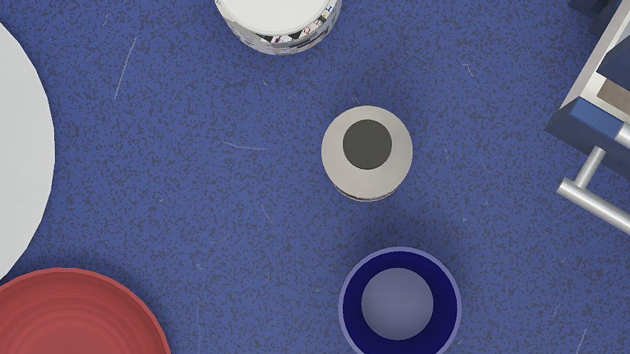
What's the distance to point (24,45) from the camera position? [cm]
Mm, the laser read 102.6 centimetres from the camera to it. Depth: 102.6 centimetres.
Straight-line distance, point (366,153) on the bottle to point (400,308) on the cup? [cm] 18.3 centimetres
